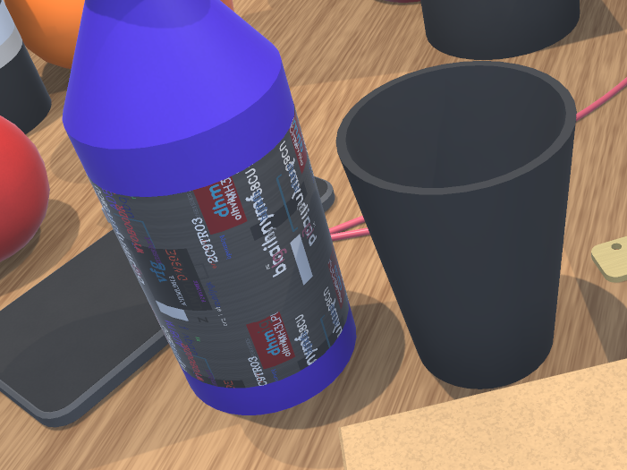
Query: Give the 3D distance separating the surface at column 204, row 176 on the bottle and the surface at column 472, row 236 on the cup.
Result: 7.7 centimetres.
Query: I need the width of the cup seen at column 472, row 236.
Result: 6.2 centimetres.
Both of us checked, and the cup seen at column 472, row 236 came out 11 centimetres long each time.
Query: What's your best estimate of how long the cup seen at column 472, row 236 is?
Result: 11 centimetres.
